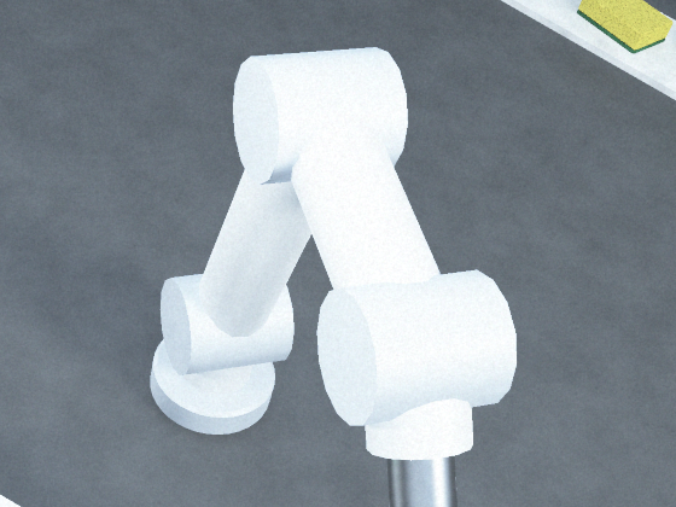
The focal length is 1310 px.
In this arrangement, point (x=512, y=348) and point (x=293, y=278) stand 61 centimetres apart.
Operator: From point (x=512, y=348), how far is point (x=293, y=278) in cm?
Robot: 61 centimetres.
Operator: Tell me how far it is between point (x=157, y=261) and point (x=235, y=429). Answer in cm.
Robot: About 24.9 centimetres.
